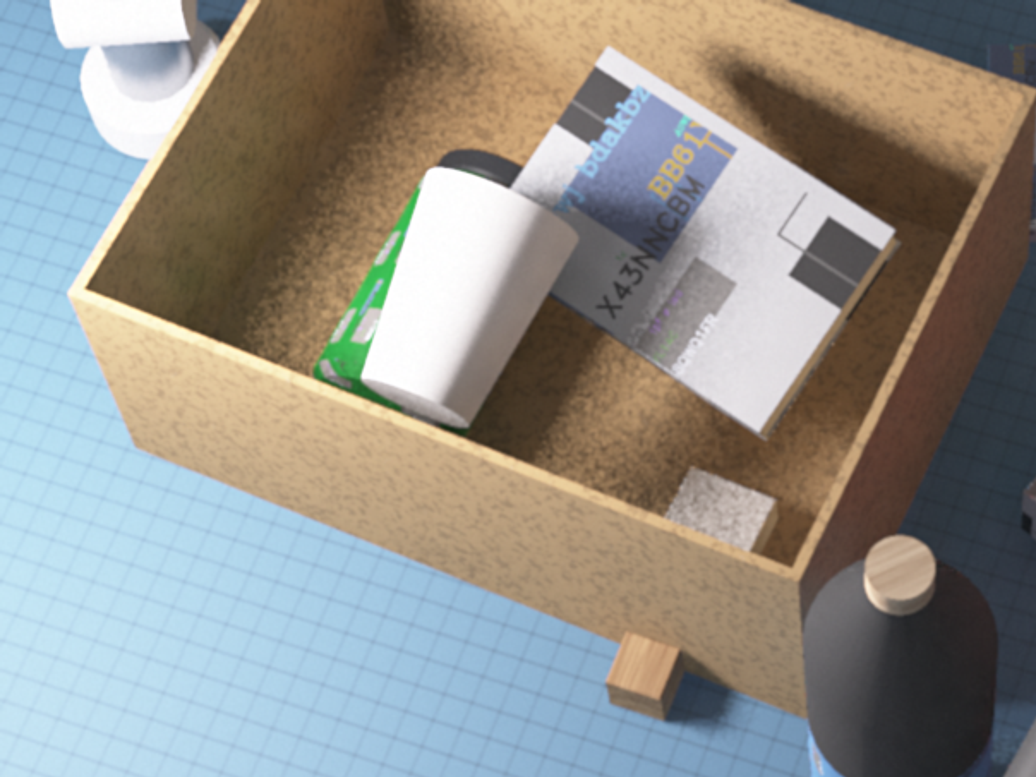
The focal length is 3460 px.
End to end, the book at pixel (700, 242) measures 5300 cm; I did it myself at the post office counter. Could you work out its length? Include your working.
5300 cm can't be right, so I'll go by the picture.
Distance from the camera ≈ 179.0 cm
Opposite edges: (542, 143), (835, 339)
Size in the image = √((835 − 542)² + (339 − 143)²) = 353 px
True size = distance from the camera × size in the image / focal length = 179.0 × 353 / 3460 = 18.3 cm
